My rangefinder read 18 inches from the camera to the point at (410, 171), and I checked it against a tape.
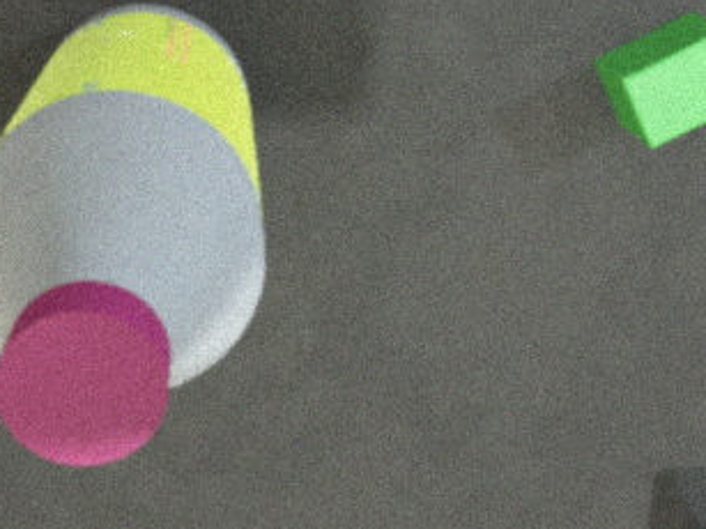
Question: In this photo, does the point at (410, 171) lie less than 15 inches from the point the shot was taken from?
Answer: no

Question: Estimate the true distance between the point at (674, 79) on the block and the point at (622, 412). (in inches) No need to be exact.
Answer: 6 inches

